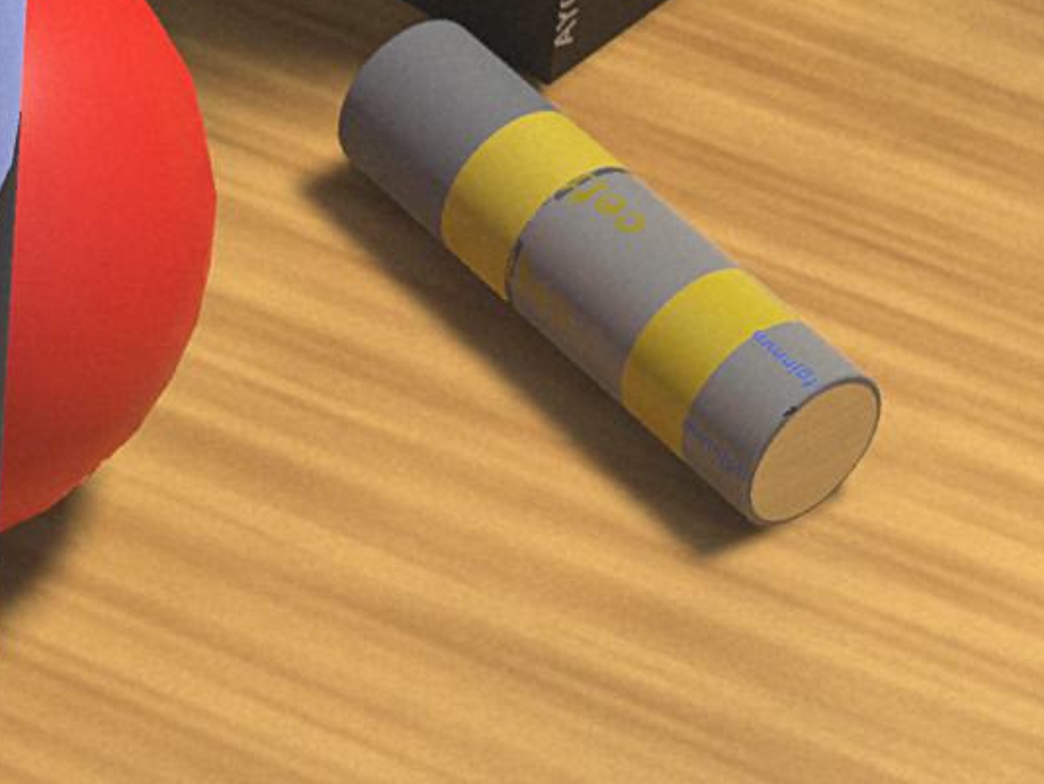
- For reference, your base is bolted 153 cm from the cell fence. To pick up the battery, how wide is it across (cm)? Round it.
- 2 cm
